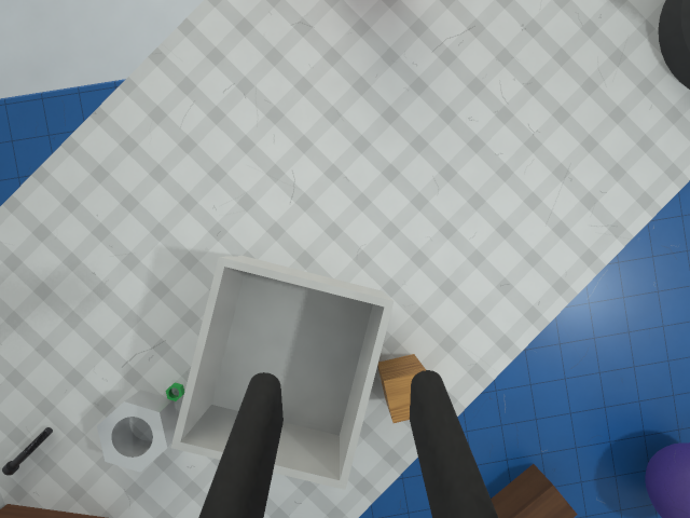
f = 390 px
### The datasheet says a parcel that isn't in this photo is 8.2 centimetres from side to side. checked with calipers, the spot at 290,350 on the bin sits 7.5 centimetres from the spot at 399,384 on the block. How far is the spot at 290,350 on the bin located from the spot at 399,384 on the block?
7.5 centimetres

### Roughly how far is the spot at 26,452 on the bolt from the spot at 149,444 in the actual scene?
about 7.7 centimetres

